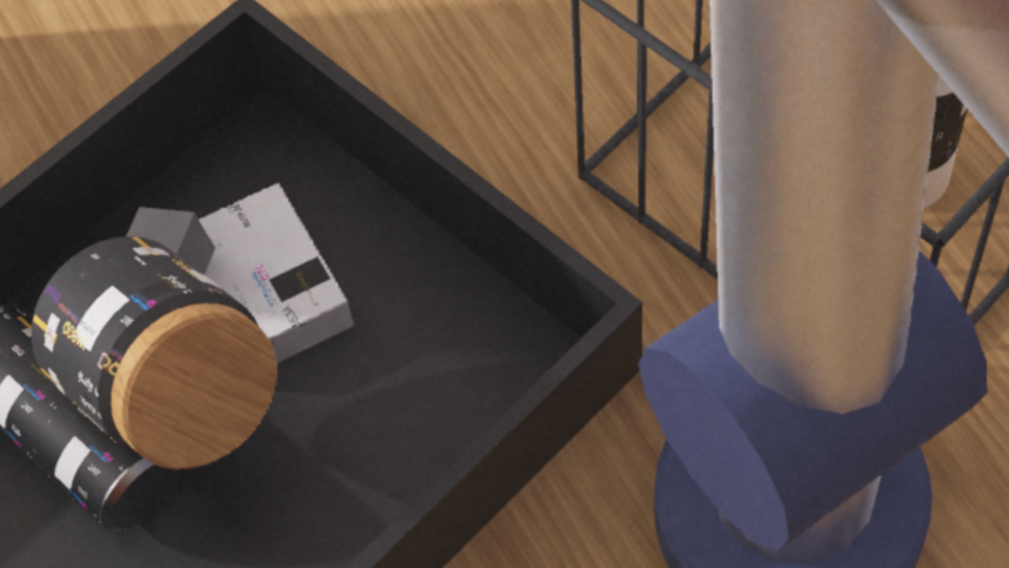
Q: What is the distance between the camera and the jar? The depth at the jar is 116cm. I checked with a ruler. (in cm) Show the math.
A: Depth ≈ 116.0 cm (as stated)
There's nothing to calculate: the depth is 116.0 cm.
